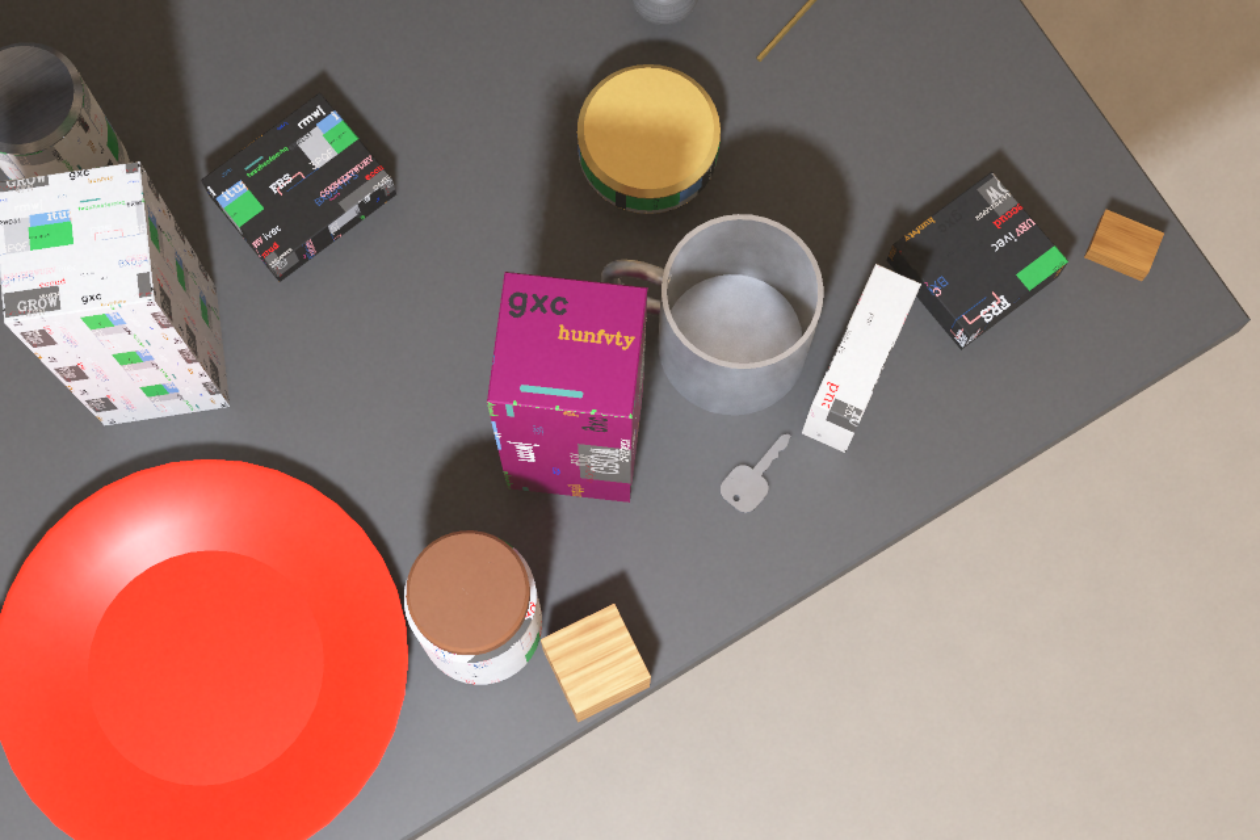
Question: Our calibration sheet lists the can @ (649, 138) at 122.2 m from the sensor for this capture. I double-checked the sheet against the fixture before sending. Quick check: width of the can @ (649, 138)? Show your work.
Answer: 122.2 m can't be right, so I'll go by the picture.
Distance from the camera ≈ 122.2 cm
Opposite edges: (578, 139), (719, 139)
Span in the image = 719 − 578 = 141 px
Focal length ≈ 2070 px
Real span = distance from the camera × span in the image ÷ focal length = 122.2 × 141 ÷ 2070 = 8.3 cm
